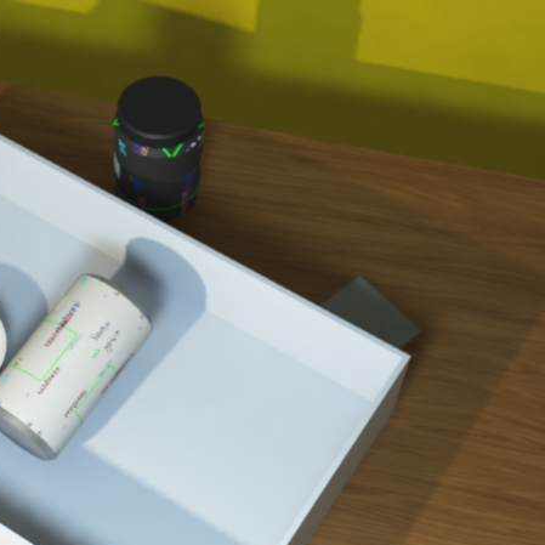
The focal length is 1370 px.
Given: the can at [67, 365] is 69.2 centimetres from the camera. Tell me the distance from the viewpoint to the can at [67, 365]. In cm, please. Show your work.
Depth = 69.2 cm (given)
Answer: 69.2 cm
